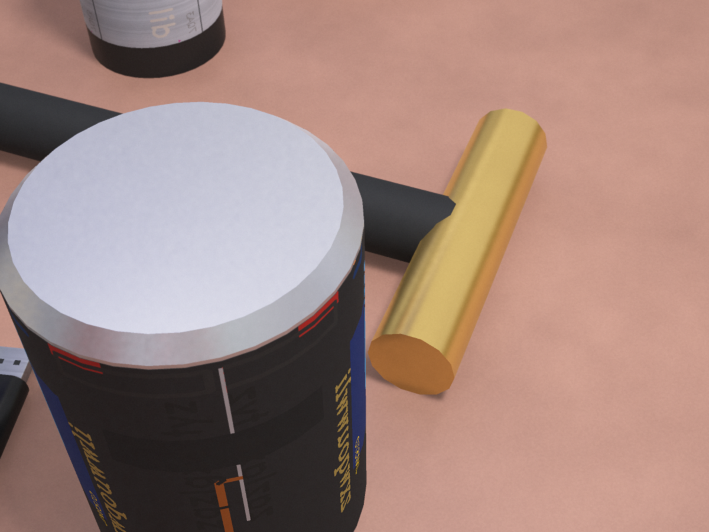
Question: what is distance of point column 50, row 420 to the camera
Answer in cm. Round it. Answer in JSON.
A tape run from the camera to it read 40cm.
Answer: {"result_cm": 40}

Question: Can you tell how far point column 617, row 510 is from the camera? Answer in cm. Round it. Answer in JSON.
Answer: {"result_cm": 37}

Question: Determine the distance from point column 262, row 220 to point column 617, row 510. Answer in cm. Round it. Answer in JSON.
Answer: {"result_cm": 19}

